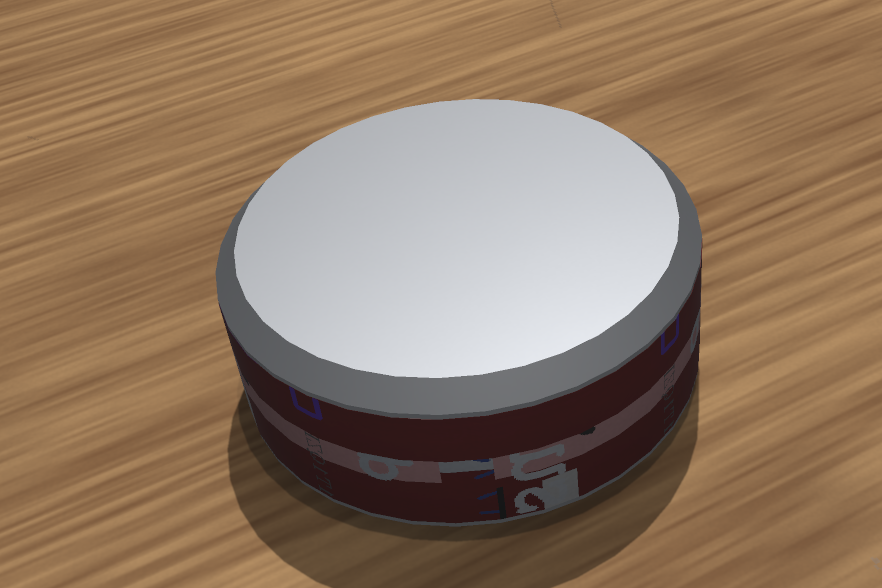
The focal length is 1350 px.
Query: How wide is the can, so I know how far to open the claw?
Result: About 8 centimetres.
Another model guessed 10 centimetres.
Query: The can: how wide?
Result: About 8 centimetres.
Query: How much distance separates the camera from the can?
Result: About 21.9 centimetres.
